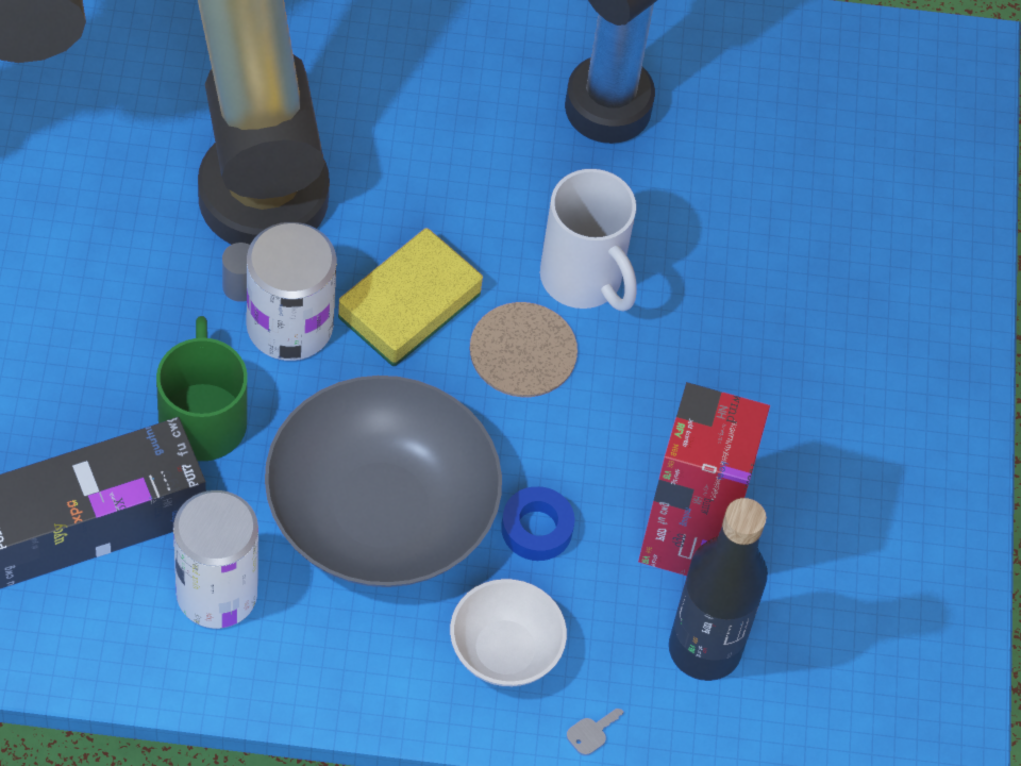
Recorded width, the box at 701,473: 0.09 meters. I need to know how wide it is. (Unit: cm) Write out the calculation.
True size: about 9.0 cm (your figure)
No estimate is needed, so the answer is 9.0 cm.
